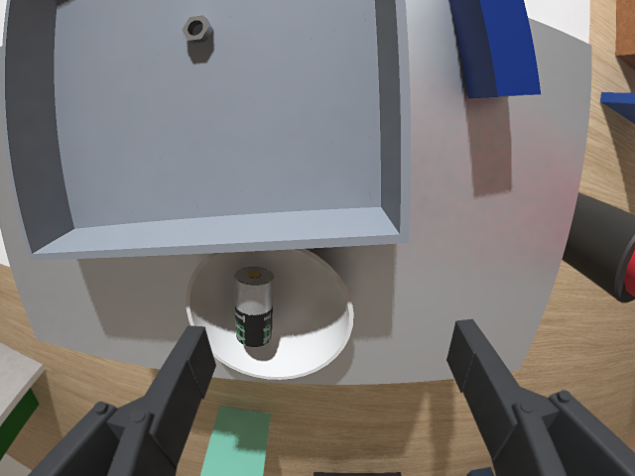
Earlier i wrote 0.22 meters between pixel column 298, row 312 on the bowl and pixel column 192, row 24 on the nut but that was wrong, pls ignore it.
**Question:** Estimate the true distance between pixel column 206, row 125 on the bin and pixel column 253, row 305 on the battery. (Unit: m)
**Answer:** 0.118 meters

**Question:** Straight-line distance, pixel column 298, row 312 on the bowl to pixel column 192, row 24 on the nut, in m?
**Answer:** 0.211 meters

